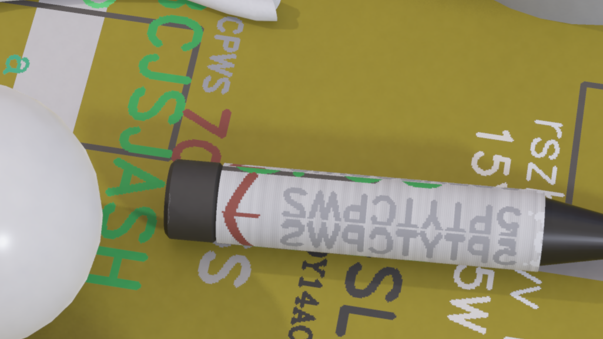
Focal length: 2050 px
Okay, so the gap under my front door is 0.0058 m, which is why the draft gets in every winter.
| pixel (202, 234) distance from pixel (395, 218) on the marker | 0.042 m |
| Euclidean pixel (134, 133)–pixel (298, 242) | 0.052 m |
